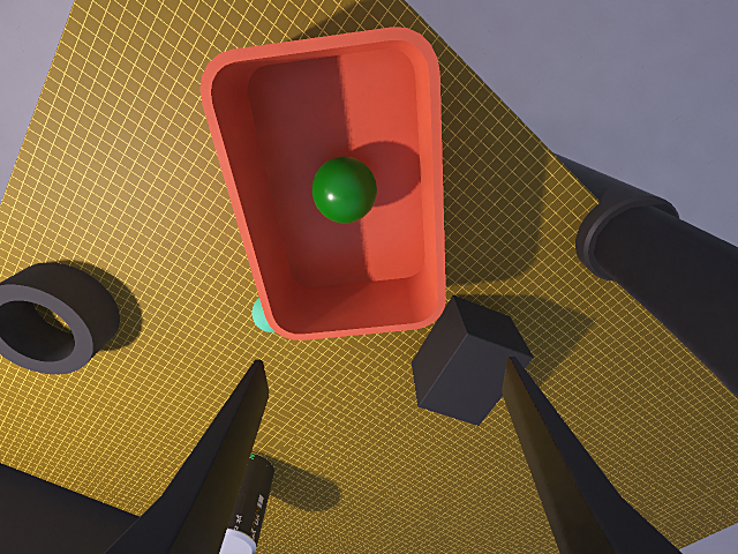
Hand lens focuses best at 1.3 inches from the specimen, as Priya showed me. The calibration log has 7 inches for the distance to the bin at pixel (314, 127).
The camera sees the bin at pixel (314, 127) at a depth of 7 inches.
